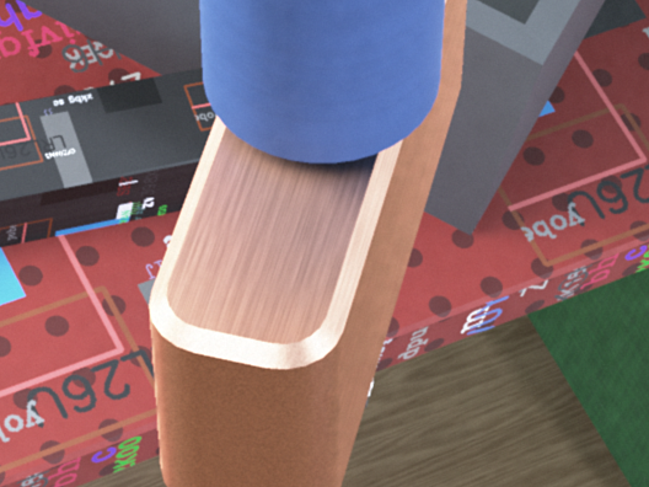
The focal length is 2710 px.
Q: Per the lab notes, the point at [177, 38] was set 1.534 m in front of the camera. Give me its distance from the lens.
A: Along the camera's viewing axis, the point at [177, 38] is 1.534 m out.
